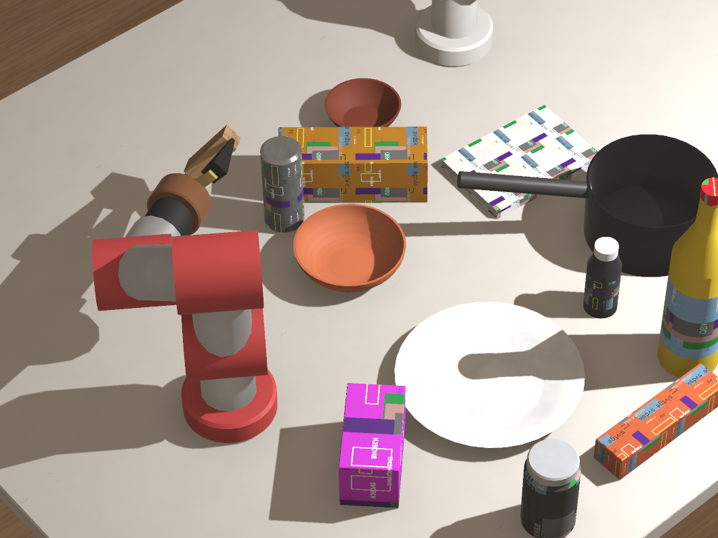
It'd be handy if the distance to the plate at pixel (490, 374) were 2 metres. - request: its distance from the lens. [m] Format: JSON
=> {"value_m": 2.69}
